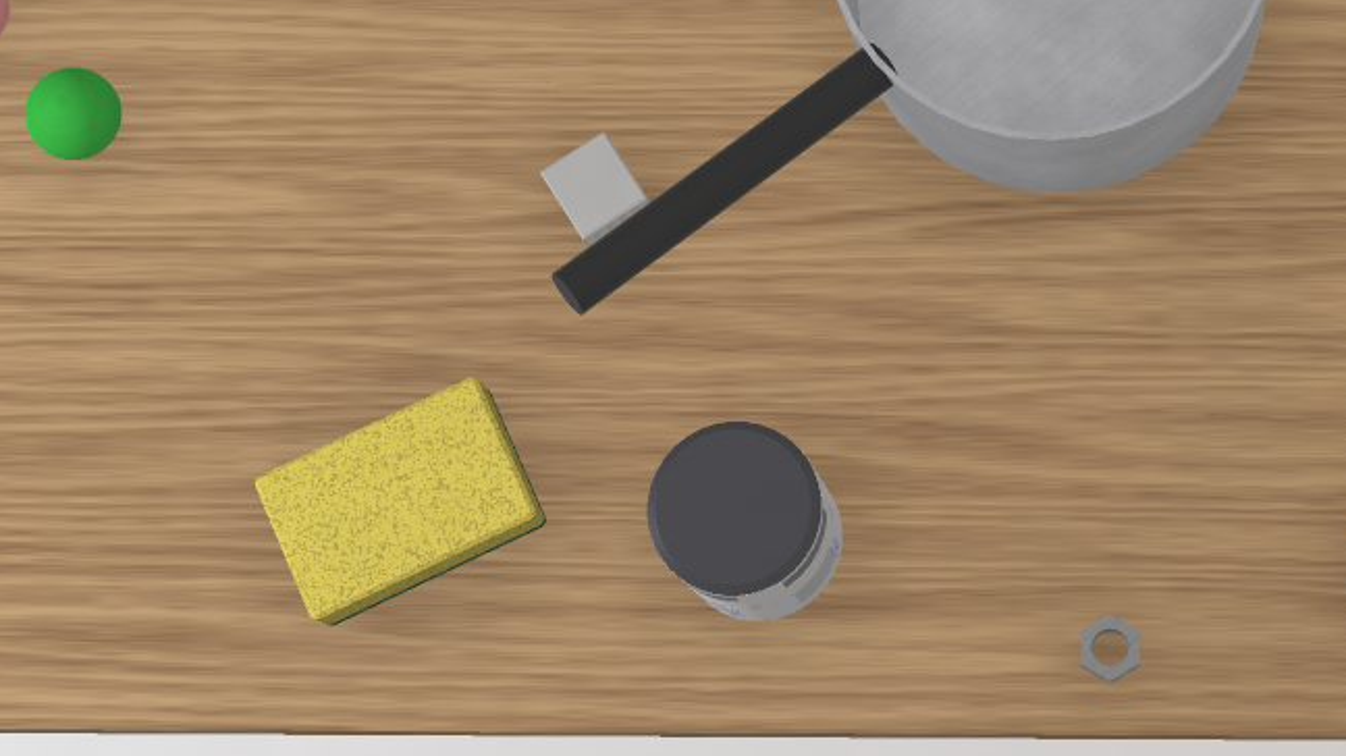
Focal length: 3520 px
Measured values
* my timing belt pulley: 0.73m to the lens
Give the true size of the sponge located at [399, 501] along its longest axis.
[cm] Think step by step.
Distance: about 156.7 cm
Edges: (284, 556), (514, 448)
Apparent size = sqrt((514 - 284)^2 + (556 - 448)^2) = 254 px
Actual size = distance * apparent size / focal length = 156.7 * 254 / 3520 = 11.3 cm
